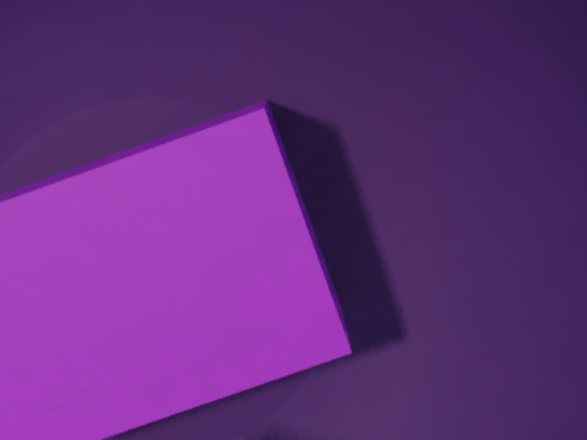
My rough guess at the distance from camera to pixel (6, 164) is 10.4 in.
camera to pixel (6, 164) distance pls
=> 7.5 in.
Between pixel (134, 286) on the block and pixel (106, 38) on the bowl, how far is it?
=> 2 in.
